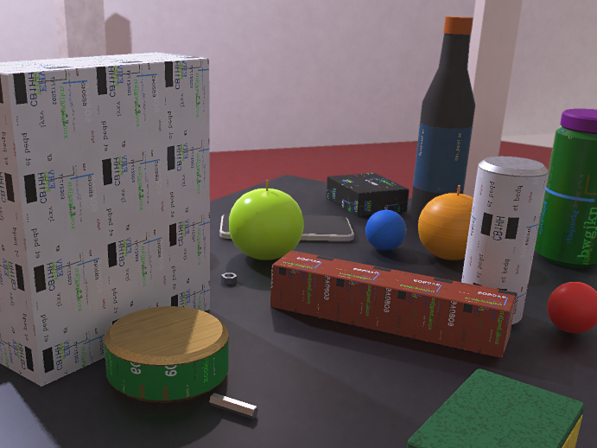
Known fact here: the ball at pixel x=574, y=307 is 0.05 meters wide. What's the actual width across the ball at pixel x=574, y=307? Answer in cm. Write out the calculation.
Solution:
Physical size ≈ 5.0 cm (your figure)
Answer: 5.0 cm
